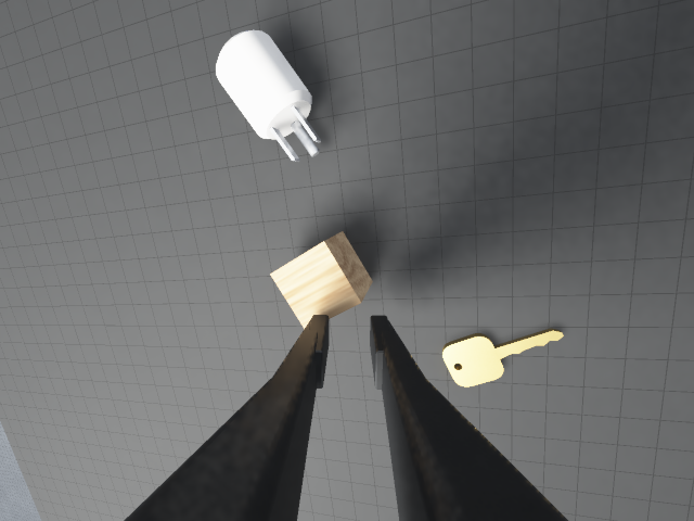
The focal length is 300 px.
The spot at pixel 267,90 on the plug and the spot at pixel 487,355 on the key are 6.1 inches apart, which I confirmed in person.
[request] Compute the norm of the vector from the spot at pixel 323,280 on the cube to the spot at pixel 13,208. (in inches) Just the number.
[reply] 9.5
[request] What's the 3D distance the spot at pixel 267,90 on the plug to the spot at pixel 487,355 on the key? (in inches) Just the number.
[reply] 6.1
